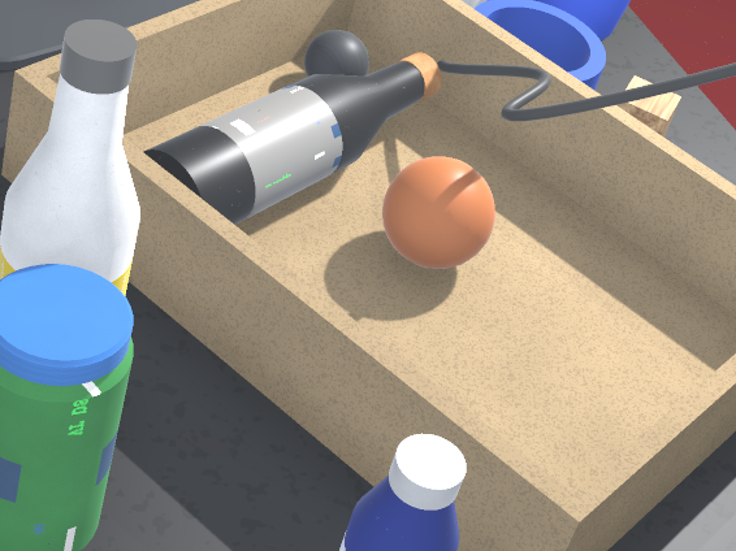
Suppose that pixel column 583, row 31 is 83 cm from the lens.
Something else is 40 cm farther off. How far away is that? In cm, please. 123 cm
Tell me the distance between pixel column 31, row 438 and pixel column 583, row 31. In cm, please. 41 cm
